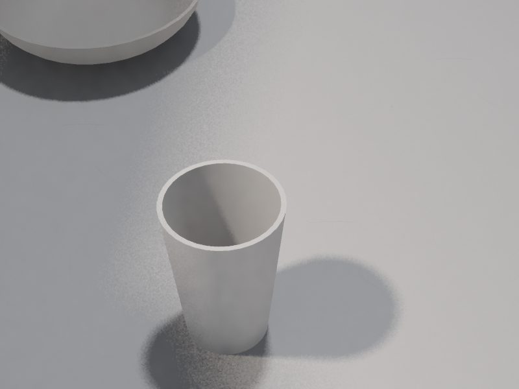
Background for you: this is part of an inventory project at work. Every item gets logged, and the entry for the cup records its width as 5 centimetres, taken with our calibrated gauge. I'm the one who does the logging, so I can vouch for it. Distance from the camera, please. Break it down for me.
Real size = 5.0 cm (given)
Opposite edges: (166, 247), (277, 265)
Apparent size = √((277 - 166)² + (265 - 247)²) = 112 px
Focal length ≈ 1070 px
Depth = focal length × real size / apparent size = 1070 × 5.0 / 112 = 47.8 cm
